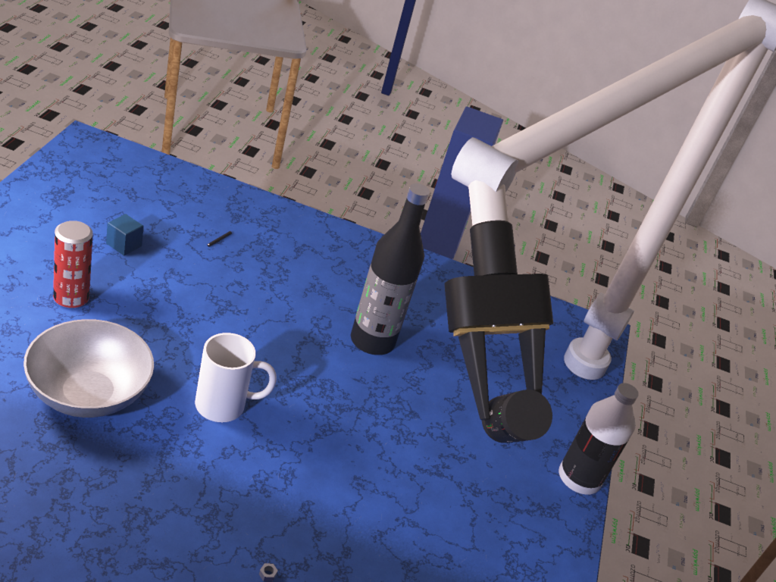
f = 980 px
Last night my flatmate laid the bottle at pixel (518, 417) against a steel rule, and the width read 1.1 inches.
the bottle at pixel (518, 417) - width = 1.1 inches.
